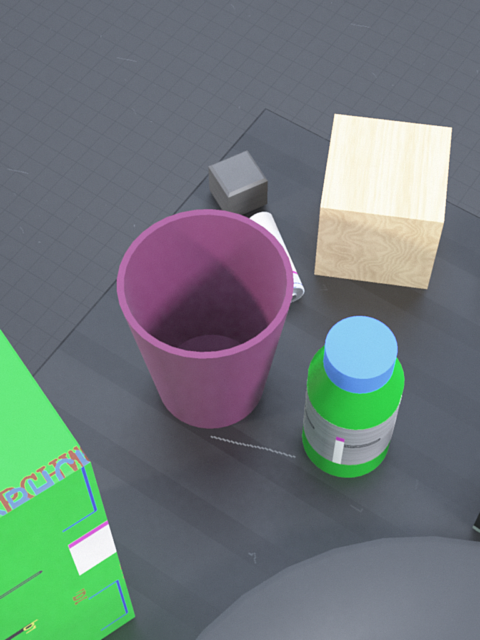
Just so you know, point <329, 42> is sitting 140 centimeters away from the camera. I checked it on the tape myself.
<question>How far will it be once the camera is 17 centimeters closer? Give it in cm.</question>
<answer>123 centimeters</answer>
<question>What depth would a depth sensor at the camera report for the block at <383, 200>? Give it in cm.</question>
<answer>roughly 45.4 centimeters</answer>
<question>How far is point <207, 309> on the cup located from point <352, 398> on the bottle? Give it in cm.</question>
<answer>roughly 8.9 centimeters</answer>
